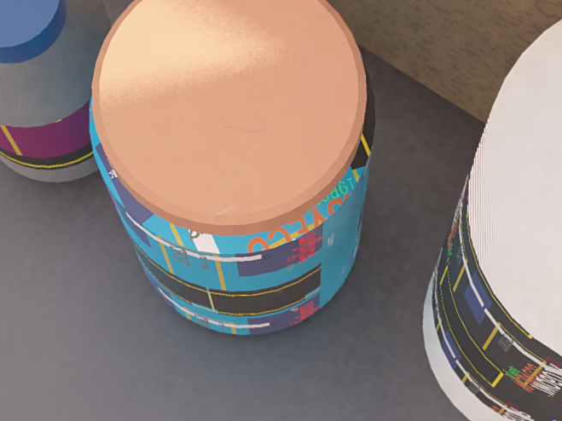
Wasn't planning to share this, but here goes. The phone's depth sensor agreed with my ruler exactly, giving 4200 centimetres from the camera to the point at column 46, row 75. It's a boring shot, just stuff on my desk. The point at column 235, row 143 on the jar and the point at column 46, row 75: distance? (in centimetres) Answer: Around 8.8 centimetres, point to point.
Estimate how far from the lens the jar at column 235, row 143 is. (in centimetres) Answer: 39.3 centimetres.
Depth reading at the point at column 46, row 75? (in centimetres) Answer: It looks closer to 46 centimetres, so I'd double-check that 4200 centimetres.
